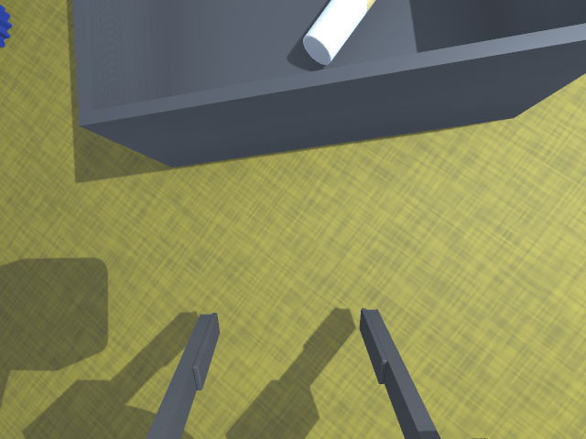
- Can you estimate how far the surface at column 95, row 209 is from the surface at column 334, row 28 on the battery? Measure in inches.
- Approx. 7 inches
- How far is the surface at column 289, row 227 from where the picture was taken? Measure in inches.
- Approx. 6 inches
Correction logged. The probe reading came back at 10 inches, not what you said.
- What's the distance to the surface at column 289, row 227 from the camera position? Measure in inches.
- 10 inches
